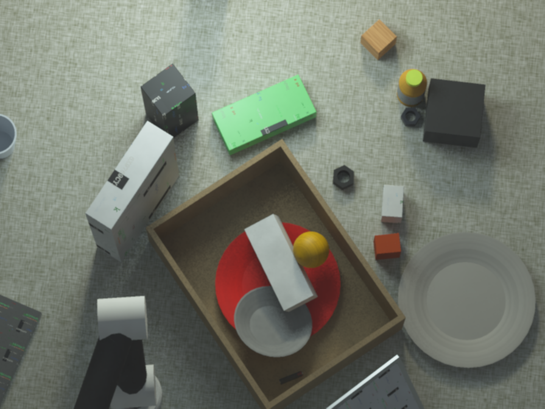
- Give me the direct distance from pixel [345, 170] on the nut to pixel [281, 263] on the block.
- Roughly 0.23 m.
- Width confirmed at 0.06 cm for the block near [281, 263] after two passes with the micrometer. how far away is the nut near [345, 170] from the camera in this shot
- Approximately 4.26 m.
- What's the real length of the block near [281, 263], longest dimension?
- Roughly 0.17 m at its longest.
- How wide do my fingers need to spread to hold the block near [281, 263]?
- 0.06 cm can't be right. It looks like about 0.06 m.
